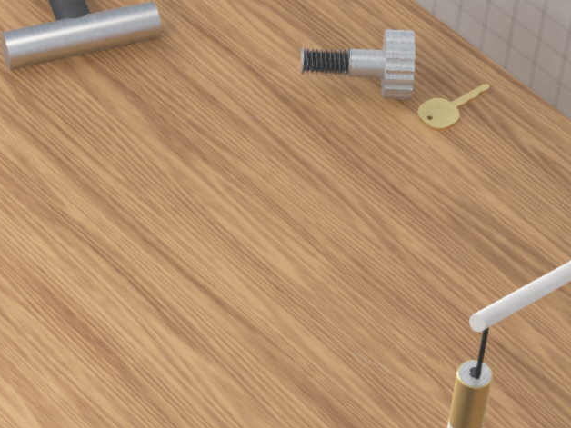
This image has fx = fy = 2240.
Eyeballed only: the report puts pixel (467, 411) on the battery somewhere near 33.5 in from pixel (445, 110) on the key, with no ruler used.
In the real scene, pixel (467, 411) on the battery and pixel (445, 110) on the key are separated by 26.3 in, point to point.
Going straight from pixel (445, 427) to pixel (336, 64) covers 11.6 in.
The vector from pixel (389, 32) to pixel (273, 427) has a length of 12.5 in.
